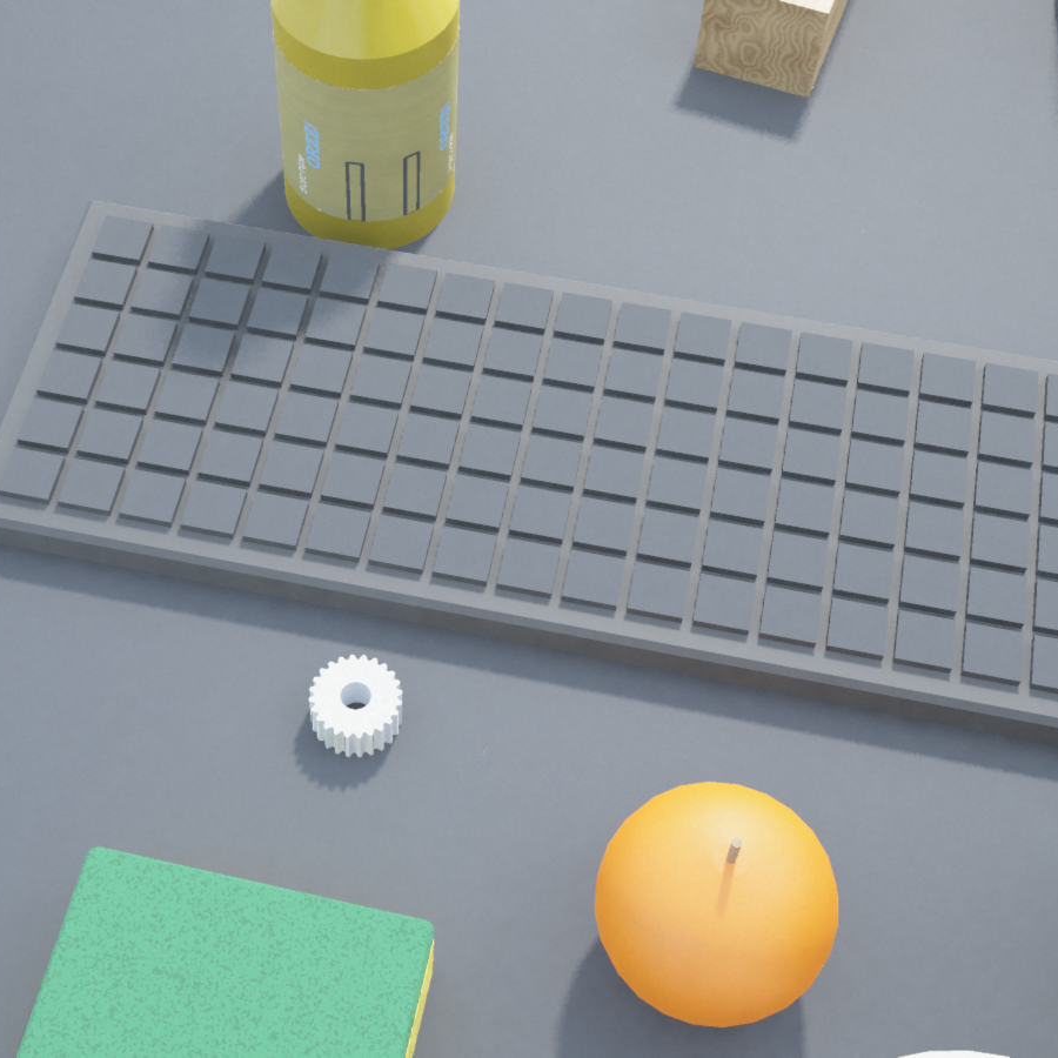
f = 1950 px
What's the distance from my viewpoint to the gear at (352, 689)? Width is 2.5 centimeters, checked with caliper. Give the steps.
Physical size = 2.5 cm (as stated)
Edges: (310, 705), (401, 705)
Size in the image = 401 - 310 = 91 px
Depth = focal length × physical size / size in the image = 1950 × 2.5 / 91 = 53.6 cm
